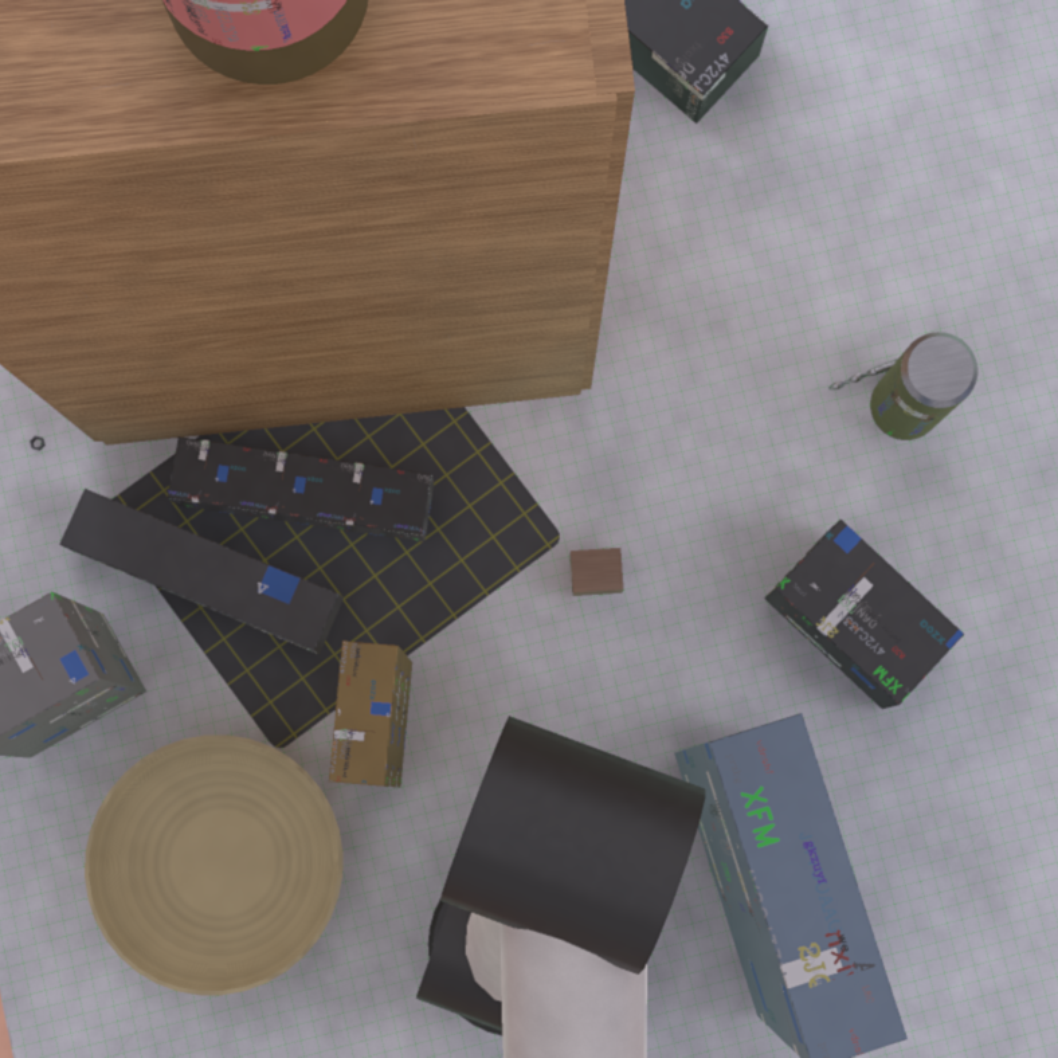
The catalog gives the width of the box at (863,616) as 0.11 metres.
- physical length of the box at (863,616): 0.17 metres
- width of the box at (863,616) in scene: 0.11 metres
